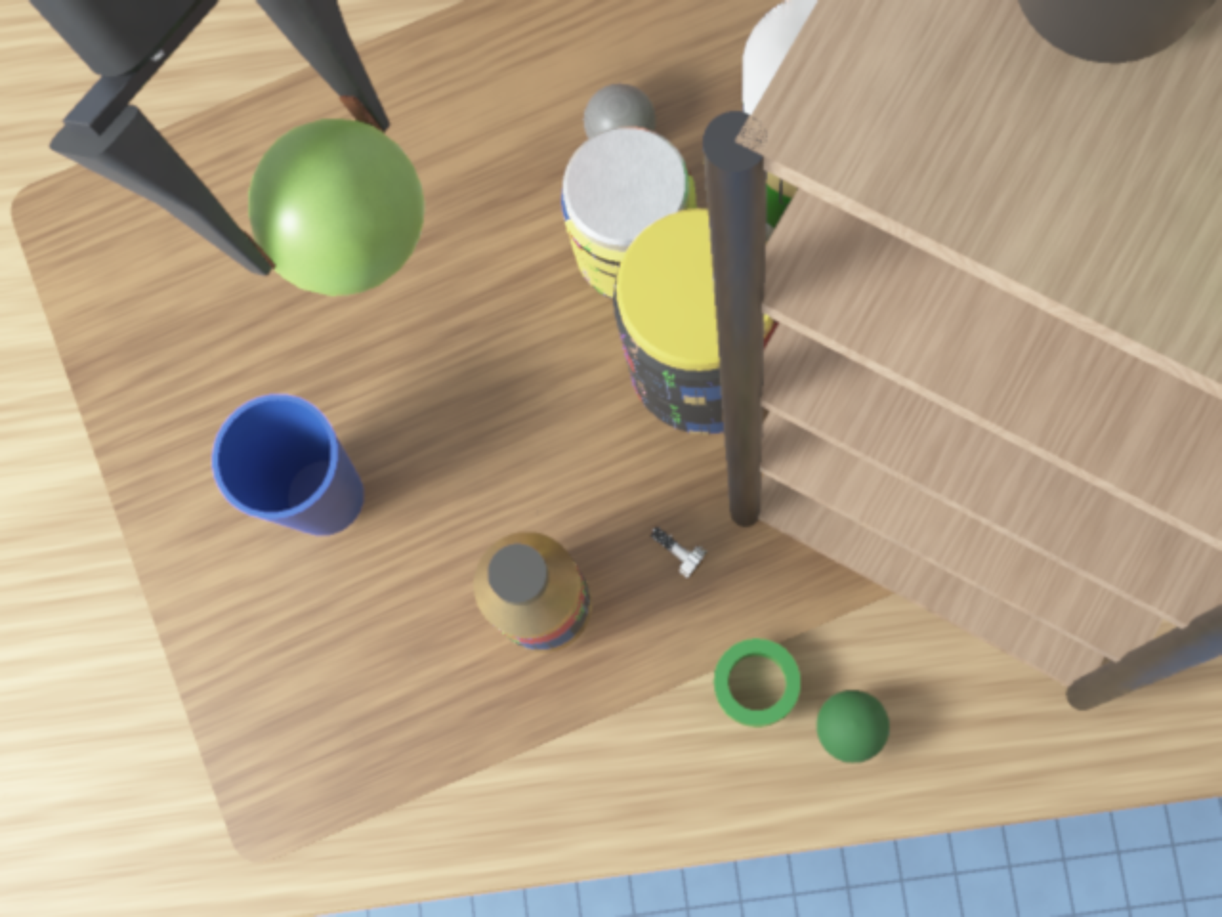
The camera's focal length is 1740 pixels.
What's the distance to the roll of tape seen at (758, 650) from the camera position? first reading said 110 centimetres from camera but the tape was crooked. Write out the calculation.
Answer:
Physical span: about 4.6 cm
Edge pixels: (715, 682), (799, 682)
Span in pixels = 799 - 715 = 84 px
Depth = focal length * physical span / span in pixels = 1740 * 4.6 / 84 = 95.3 cm
